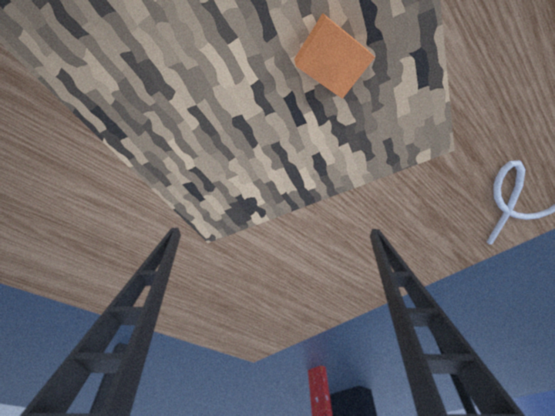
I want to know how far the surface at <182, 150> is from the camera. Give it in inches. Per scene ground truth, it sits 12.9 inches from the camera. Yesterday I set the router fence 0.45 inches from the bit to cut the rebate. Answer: 12.9 inches.
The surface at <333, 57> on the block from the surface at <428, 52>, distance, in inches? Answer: Around 3.7 inches.
